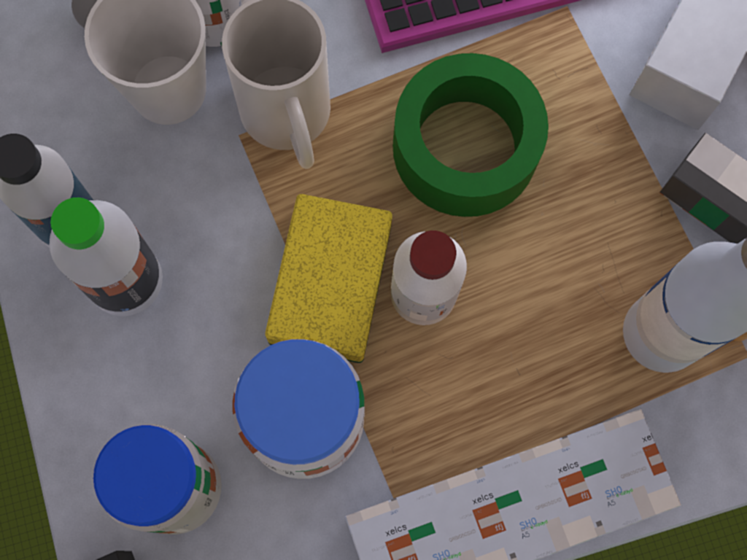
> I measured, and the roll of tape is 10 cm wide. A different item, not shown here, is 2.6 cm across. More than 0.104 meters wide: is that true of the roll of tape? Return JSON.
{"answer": false}
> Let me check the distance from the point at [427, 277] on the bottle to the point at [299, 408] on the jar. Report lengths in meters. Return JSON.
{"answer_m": 0.107}
